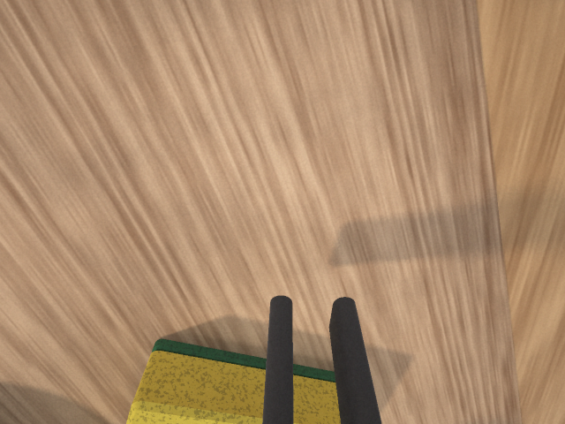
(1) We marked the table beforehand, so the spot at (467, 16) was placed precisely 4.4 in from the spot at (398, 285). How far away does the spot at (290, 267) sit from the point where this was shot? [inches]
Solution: 5.3 in
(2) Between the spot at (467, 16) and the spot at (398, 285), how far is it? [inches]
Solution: 4.4 in
